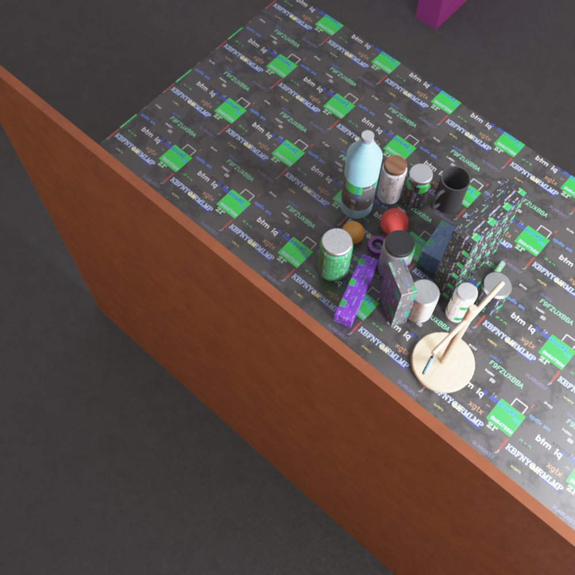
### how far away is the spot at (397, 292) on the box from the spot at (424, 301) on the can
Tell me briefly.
About 0.09 meters apart.

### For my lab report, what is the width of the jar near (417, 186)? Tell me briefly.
Probably around 0.06 meters.

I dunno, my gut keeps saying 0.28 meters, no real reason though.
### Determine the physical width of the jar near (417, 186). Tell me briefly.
0.06 meters wide.

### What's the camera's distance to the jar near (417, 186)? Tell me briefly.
Depth: 1.99 meters.

